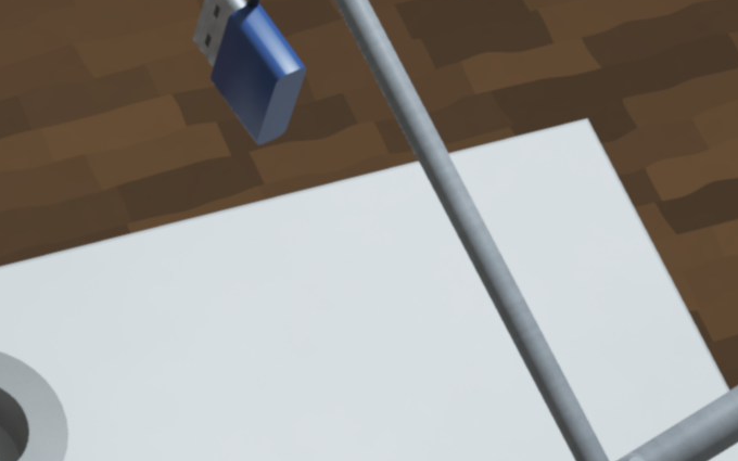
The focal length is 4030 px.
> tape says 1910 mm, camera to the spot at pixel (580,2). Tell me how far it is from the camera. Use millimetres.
1910 mm
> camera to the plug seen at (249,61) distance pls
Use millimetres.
808 mm
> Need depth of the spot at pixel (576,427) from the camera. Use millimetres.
759 mm
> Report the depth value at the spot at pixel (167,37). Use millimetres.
1848 mm
